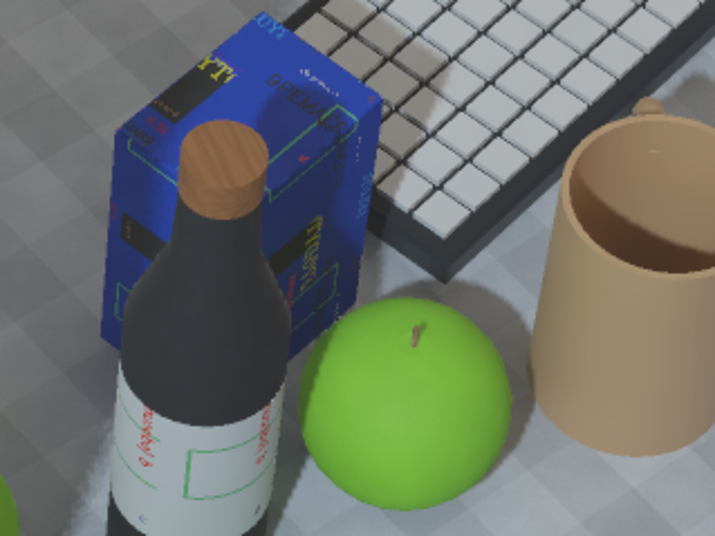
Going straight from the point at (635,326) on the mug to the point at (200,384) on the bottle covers 0.19 meters.
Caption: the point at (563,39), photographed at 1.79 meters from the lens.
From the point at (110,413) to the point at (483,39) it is 0.22 meters.
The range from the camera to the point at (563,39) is 1.79 meters.
